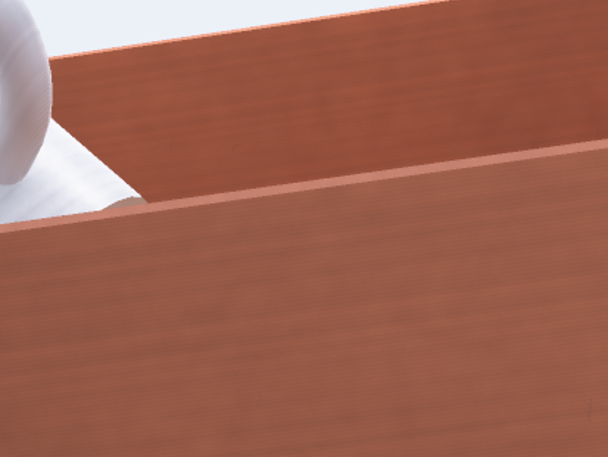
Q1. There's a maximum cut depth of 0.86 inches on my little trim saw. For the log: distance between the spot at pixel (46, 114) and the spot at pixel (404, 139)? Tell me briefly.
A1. approx 7.9 inches

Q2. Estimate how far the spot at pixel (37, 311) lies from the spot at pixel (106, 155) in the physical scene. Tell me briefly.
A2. Approximately 11.6 inches.

